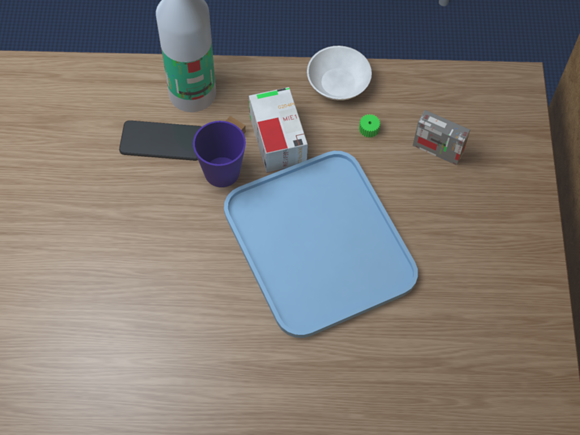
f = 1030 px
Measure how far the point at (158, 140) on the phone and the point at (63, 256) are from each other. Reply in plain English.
In the real scene, the point at (158, 140) on the phone and the point at (63, 256) are separated by 0.27 metres, point to point.
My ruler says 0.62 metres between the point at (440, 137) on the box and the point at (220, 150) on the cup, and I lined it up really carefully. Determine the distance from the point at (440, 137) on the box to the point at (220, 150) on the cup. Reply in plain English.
In the real scene, the point at (440, 137) on the box and the point at (220, 150) on the cup are separated by 0.62 metres, point to point.
